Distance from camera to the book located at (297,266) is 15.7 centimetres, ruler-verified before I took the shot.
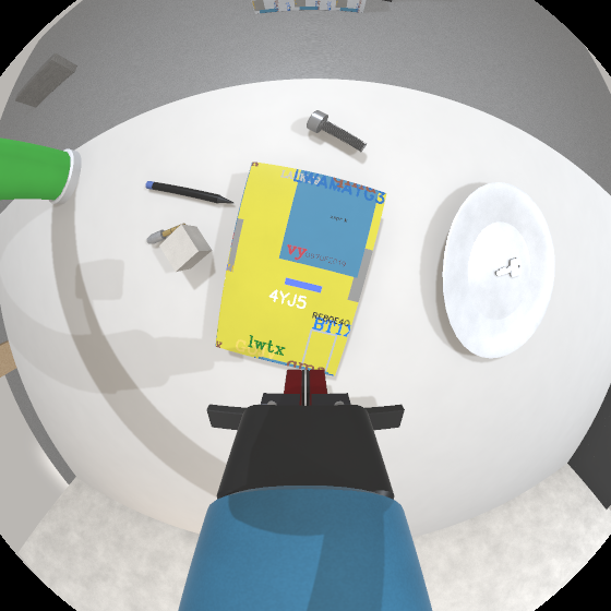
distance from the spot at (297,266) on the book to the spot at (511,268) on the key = 20.4 centimetres
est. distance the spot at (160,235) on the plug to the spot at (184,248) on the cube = 4 centimetres
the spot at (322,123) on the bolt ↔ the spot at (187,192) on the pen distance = 11.8 centimetres
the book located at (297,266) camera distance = 15.7 centimetres
